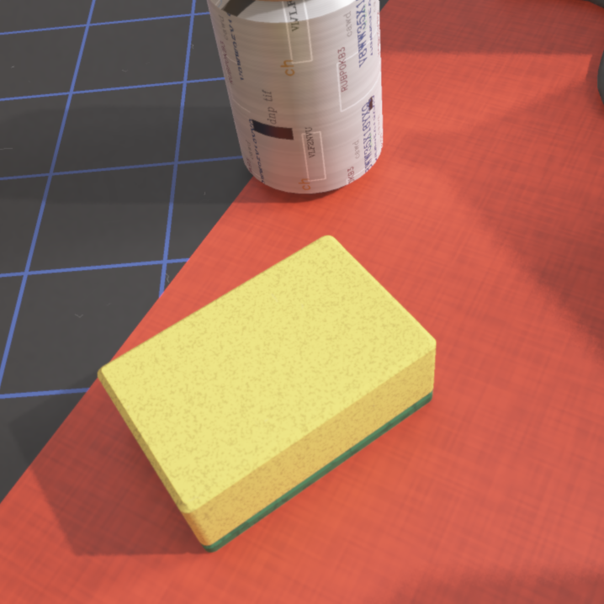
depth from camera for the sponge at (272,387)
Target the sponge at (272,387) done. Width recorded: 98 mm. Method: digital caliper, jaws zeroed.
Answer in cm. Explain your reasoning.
Actual span ≈ 9.8 cm, as given
Edge pixels: (152, 463), (403, 308)
Span in pixels = √((403 − 152)² + (463 − 308)²) = 295 px
Focal length ≈ 770 px
Distance from the camera = focal length × actual span / span in pixels = 770 × 9.8 / 295 = 25.6 cm
